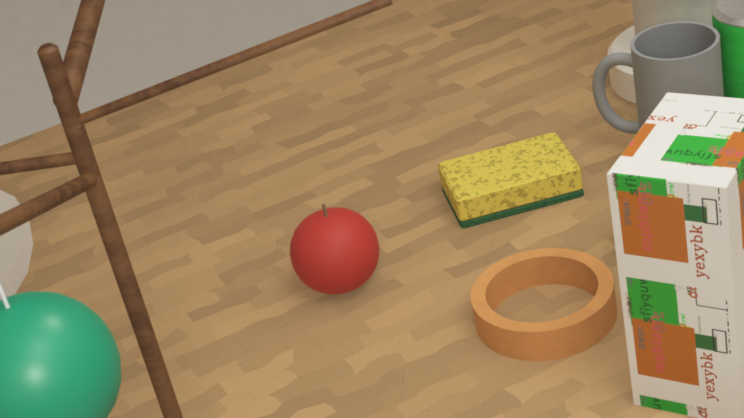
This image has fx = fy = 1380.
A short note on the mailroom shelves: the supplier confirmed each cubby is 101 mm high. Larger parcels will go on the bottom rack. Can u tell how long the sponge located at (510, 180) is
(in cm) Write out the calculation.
Distance ≈ 106.0 cm
Edge pixels: (445, 197), (576, 161)
Apparent span = √((576 - 445)² + (197 - 161)²) = 136 px
Physical span = distance × apparent span / focal length = 106.0 × 136 / 1380 = 10.4 cm
